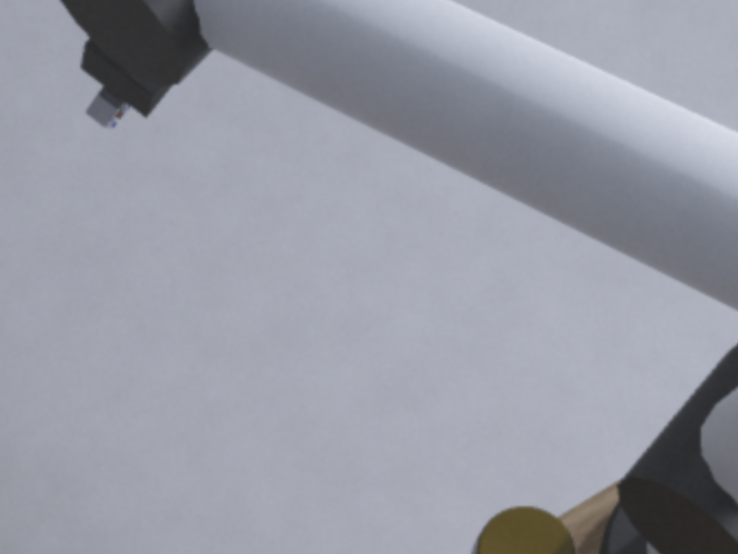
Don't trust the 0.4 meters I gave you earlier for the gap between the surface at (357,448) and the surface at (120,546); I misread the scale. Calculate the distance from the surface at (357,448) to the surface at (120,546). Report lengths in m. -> Roughly 0.26 meters.
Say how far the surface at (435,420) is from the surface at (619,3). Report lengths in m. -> Roughly 0.55 meters.
